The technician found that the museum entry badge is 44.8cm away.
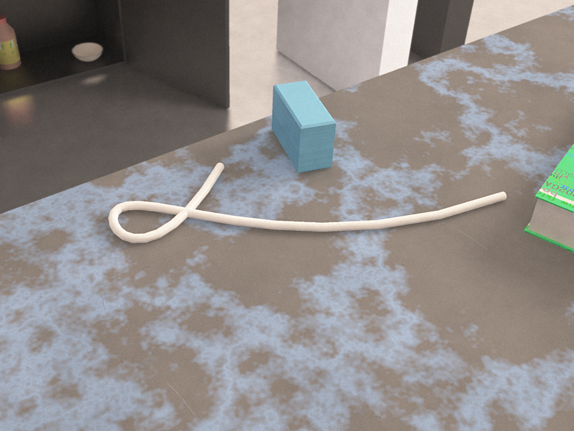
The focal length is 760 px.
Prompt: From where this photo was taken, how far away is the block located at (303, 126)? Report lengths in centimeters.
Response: 42.8cm

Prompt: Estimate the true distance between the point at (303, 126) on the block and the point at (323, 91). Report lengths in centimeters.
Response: 162.9cm

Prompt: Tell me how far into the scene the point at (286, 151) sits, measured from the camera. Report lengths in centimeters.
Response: 46cm

